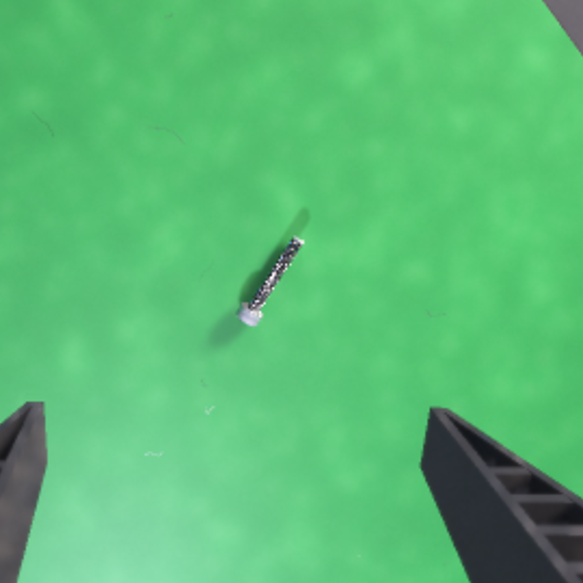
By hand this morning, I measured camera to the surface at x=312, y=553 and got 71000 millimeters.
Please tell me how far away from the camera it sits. I think there's been a mix-up: it looks like 310 millimeters, not 71000 millimeters.
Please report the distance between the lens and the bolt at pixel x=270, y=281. 257 millimeters
